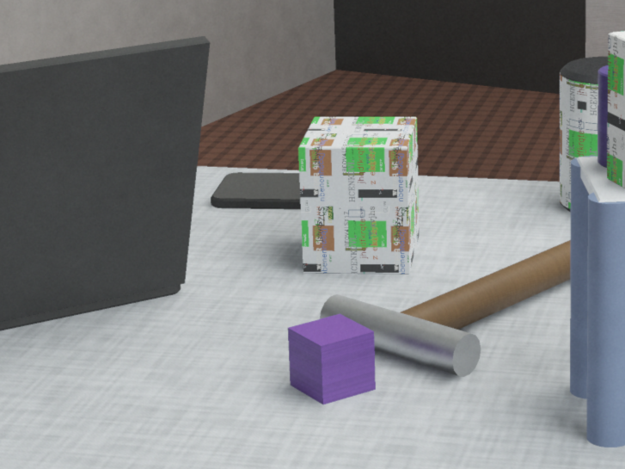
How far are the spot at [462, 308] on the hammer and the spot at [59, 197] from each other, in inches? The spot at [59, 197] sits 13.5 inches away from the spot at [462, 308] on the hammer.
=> 13.5 inches.
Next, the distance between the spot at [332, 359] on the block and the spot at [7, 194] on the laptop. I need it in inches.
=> 12.1 inches.
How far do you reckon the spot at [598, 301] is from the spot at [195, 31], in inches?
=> 195.3 inches.
